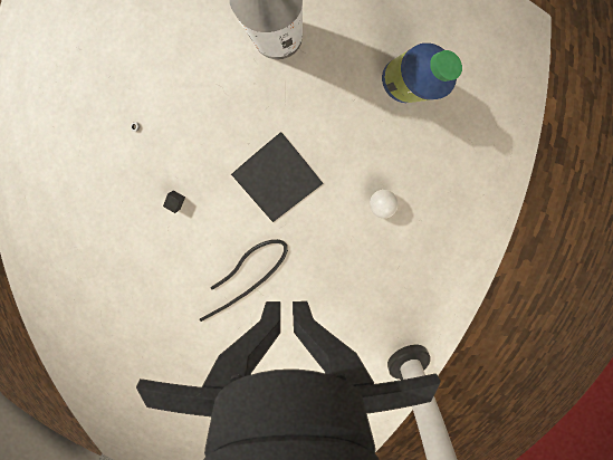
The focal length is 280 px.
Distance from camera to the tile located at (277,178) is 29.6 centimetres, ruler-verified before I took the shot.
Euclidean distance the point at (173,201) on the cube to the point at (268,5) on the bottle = 22.5 centimetres
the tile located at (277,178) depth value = 29.6 centimetres
